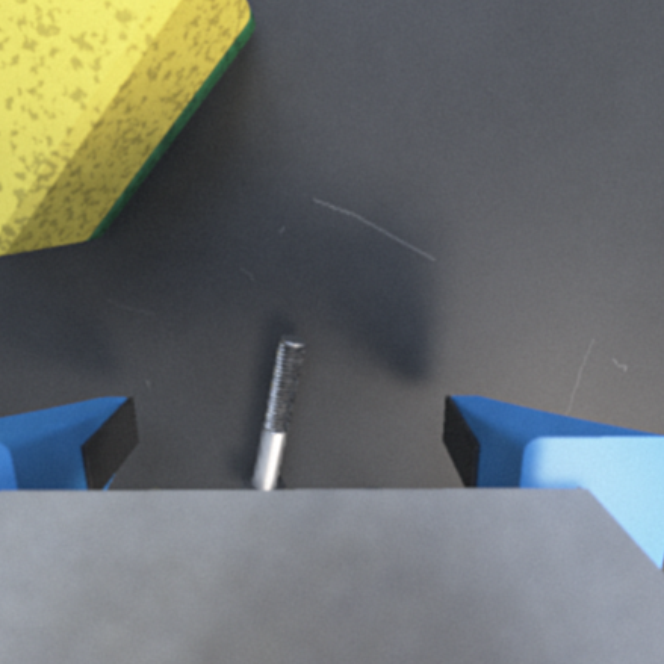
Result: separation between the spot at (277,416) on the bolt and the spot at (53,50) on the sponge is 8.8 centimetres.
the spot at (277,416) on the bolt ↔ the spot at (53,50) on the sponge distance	8.8 centimetres.
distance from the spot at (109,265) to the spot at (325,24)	7.9 centimetres.
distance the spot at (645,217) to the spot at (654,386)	4.6 centimetres.
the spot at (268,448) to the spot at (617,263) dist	10.1 centimetres.
